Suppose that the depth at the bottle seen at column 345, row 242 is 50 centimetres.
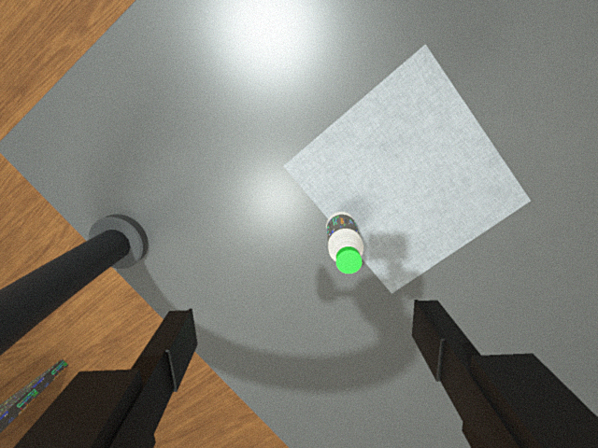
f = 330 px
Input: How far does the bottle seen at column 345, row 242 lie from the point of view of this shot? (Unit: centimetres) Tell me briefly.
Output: 50 centimetres.
